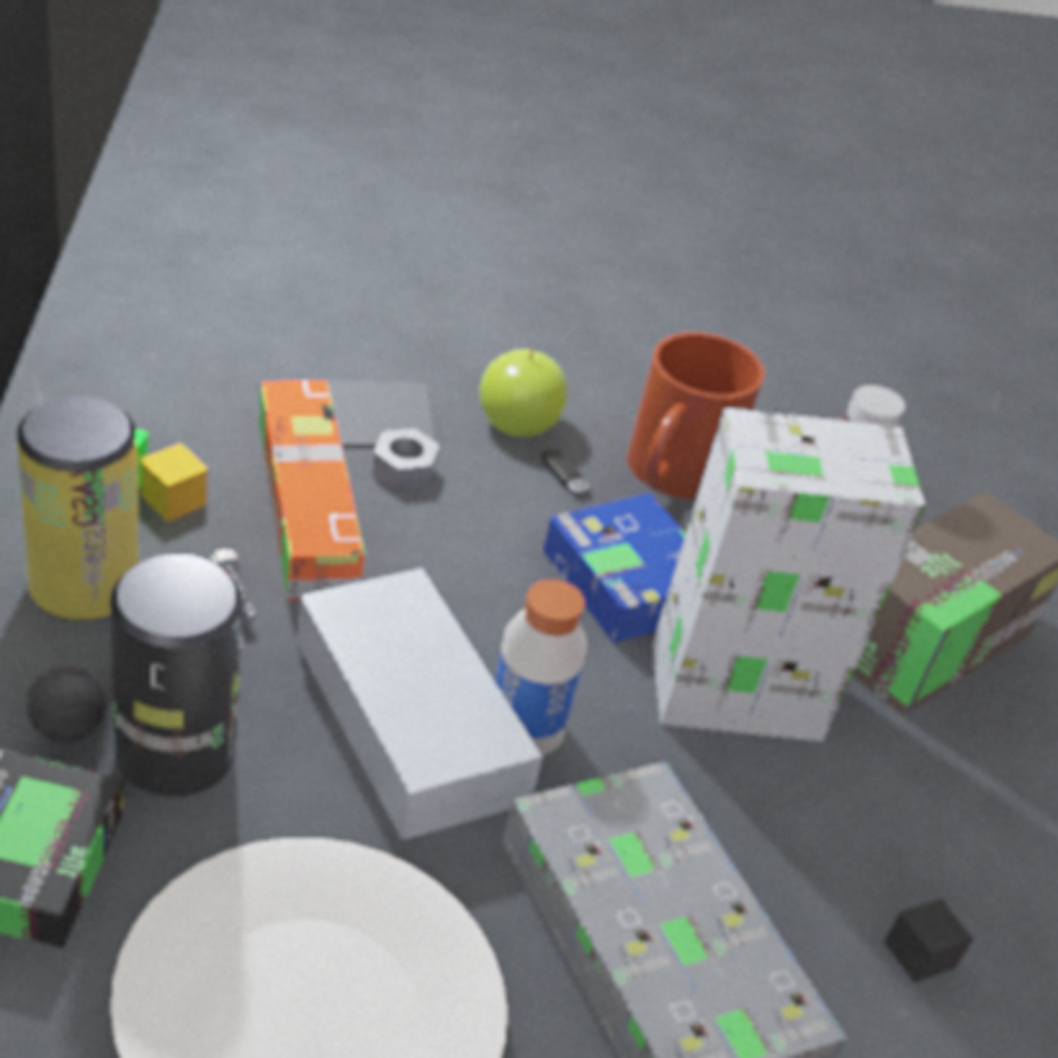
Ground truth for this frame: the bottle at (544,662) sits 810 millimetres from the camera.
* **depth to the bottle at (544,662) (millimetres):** 810
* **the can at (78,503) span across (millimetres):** 60
